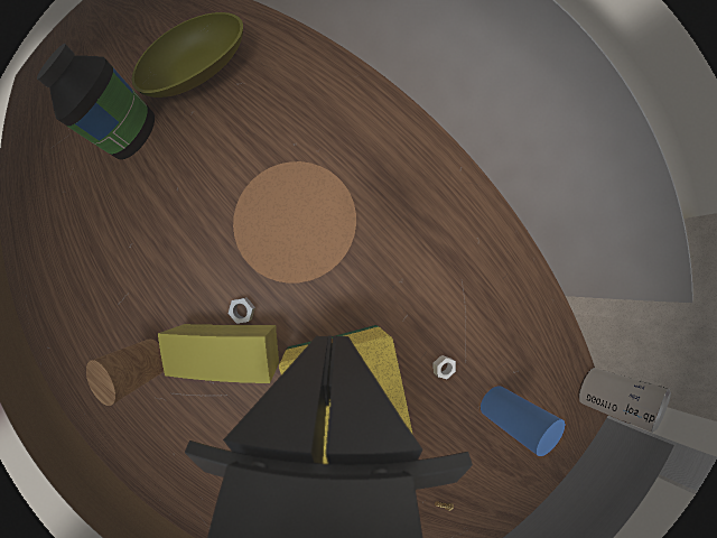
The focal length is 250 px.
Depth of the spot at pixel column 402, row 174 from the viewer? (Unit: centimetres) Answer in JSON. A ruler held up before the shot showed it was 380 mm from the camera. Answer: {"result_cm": 38}
